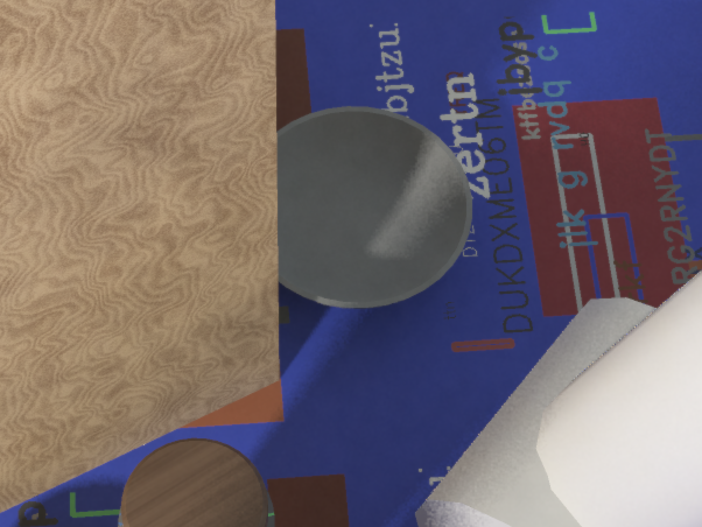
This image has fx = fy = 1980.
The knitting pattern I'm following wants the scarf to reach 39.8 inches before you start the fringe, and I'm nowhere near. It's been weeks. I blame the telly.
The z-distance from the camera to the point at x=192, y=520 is 30.3 inches.
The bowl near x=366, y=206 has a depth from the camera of 39.9 inches.
